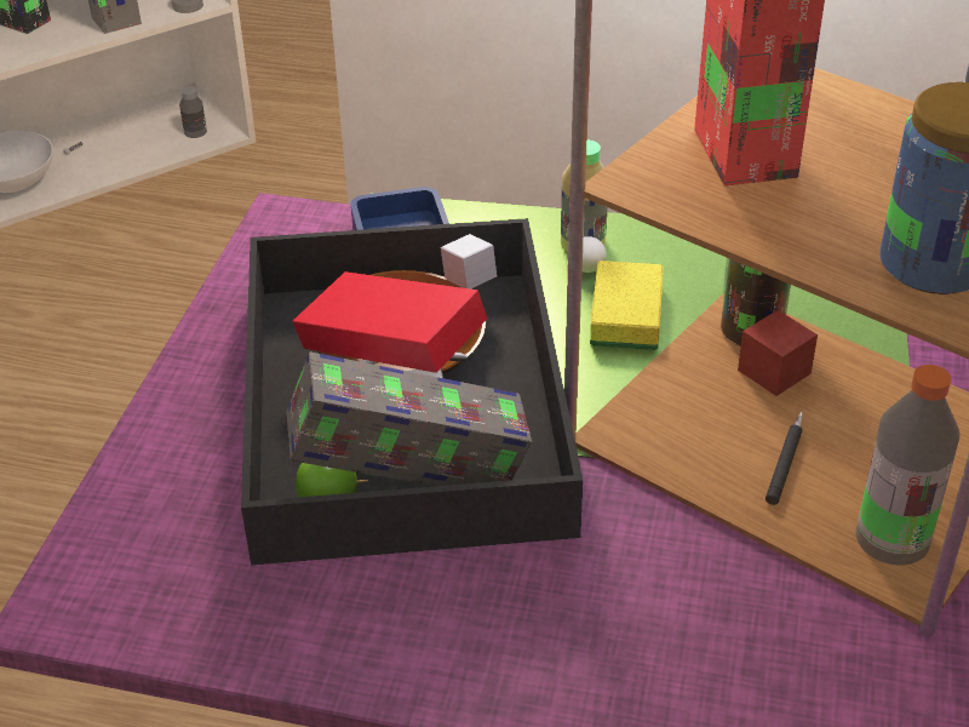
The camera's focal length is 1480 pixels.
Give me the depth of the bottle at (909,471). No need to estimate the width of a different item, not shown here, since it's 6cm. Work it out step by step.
Physical size ~ 6.3 cm
Edge pixels: (873, 454), (948, 474)
Size in the image = sqrt((948 - 873)**2 + (474 - 454)**2) = 78 px
Distance = focal length * physical size / size in the image = 1480 * 6.3 / 78 = 119.5 cm
